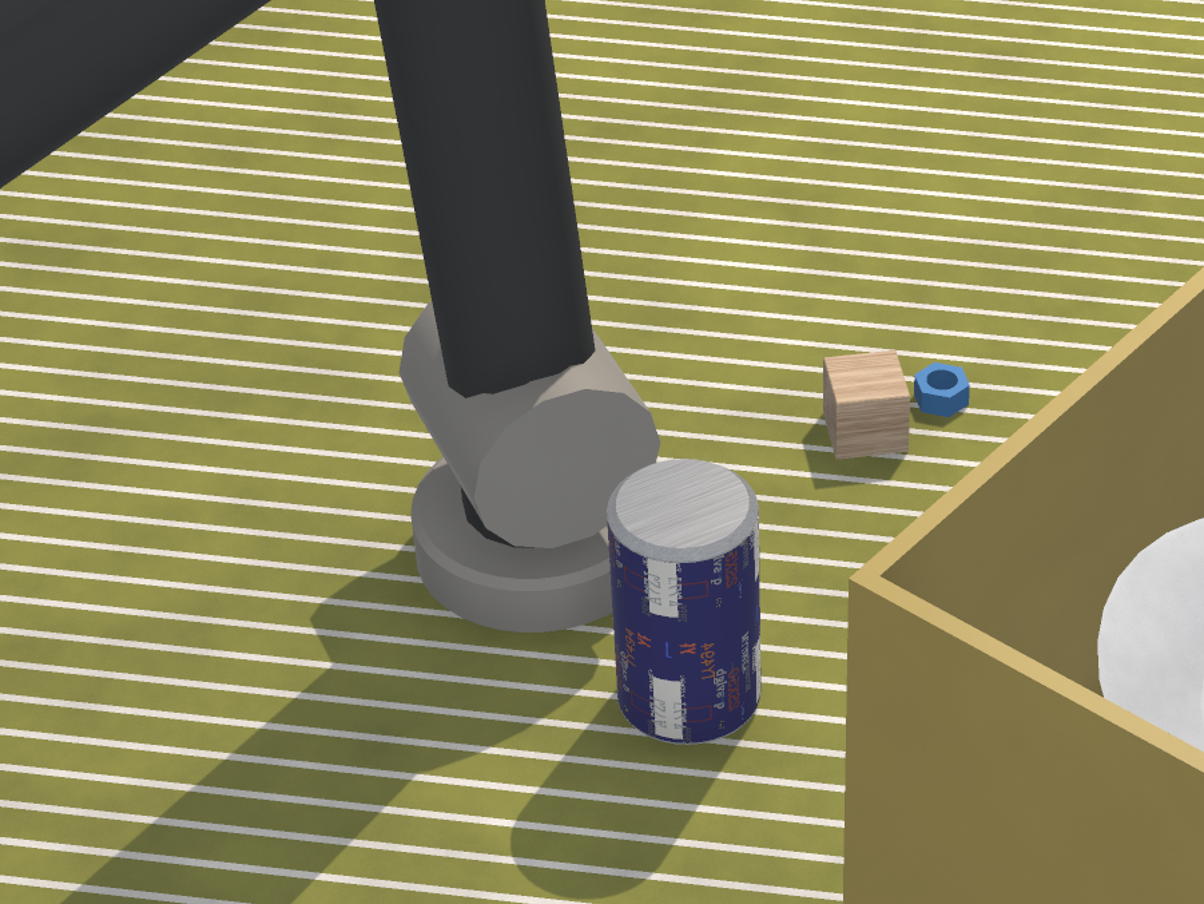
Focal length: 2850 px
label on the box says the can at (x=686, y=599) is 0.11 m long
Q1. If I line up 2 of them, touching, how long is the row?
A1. 0.22 m.

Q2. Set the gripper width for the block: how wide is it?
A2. Around 0.04 m.

